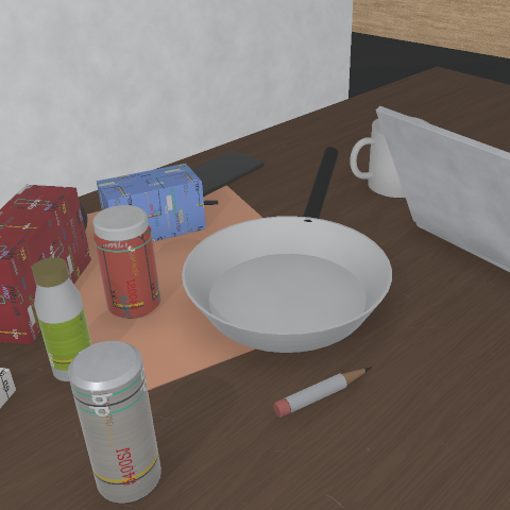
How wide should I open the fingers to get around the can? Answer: Approximately 5 centimeters.
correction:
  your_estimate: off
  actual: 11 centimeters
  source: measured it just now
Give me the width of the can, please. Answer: 11 centimeters.
